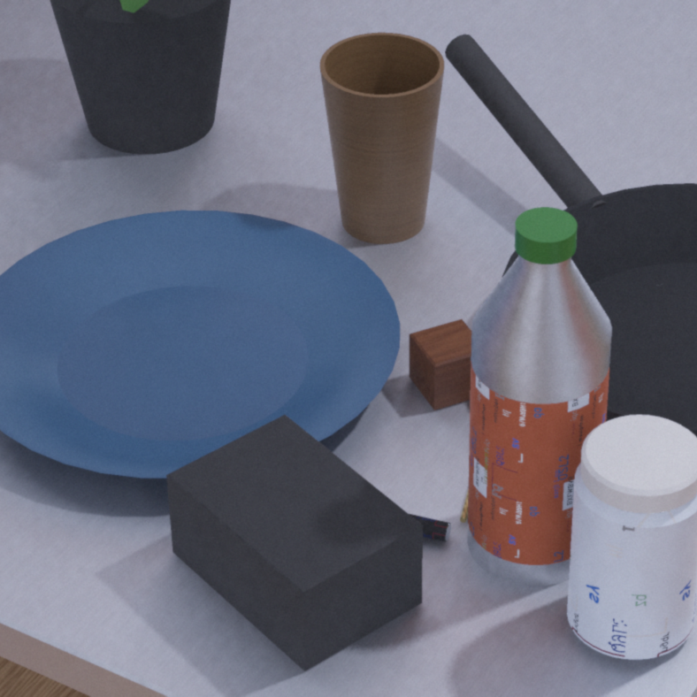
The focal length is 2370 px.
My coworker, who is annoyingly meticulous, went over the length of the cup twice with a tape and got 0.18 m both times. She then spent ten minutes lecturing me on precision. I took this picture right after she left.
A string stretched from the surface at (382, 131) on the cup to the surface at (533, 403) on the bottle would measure 0.434 m.
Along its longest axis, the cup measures 0.18 m.
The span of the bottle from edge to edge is 0.095 m.
